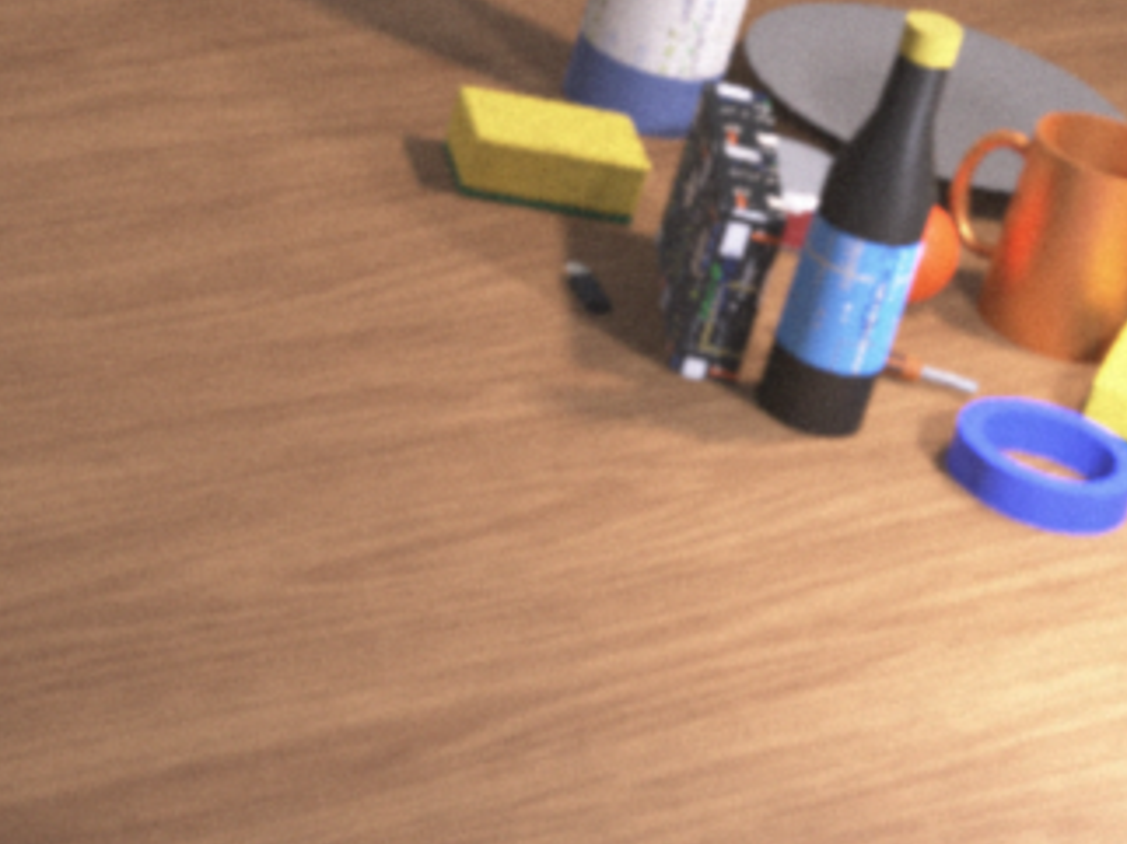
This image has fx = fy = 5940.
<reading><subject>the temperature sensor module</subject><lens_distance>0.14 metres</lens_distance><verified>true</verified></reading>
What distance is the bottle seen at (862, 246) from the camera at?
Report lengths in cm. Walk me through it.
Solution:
True span ≈ 23.7 cm
Endpoints: (801, 433), (936, 16)
Span in the image = √((936 − 801)² + (433 − 16)²) = 438 px
Depth = focal length × true span ÷ span in the image = 5940 × 23.7 ÷ 438 = 321.4 cm
